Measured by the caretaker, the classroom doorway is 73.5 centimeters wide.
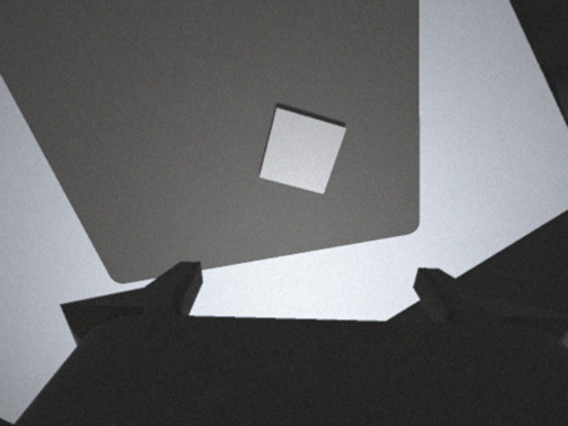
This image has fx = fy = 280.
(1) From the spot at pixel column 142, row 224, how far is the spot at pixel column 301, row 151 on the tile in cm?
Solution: around 24.5 centimeters
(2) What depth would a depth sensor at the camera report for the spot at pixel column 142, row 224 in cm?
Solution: around 39.3 centimeters
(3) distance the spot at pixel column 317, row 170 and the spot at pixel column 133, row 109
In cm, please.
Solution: around 23.5 centimeters
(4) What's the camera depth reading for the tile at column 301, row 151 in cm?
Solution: around 34.6 centimeters
